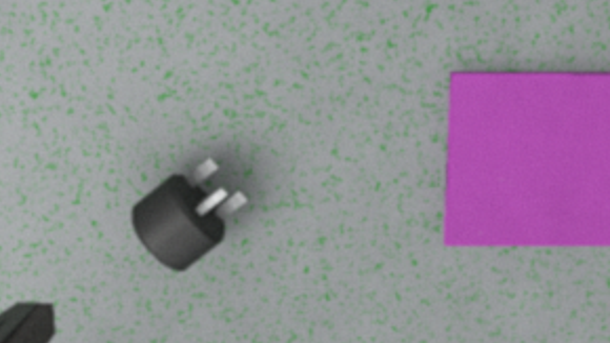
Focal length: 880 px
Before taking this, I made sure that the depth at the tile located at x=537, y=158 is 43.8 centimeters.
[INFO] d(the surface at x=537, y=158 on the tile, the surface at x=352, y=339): 13.9 centimeters.
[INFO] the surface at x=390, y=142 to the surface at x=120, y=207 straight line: 14.2 centimeters.
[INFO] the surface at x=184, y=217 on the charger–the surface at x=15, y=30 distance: 12.4 centimeters.
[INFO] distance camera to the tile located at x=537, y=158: 43.8 centimeters.
